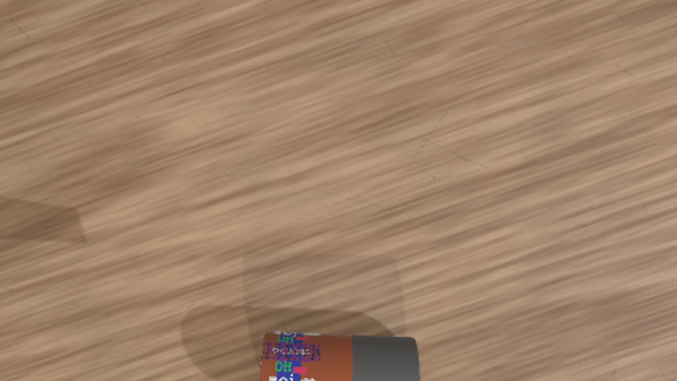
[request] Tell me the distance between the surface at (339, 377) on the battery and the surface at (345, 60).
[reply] 134 mm
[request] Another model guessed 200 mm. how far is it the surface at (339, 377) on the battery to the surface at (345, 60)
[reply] 134 mm
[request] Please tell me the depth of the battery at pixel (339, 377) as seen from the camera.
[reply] 219 mm
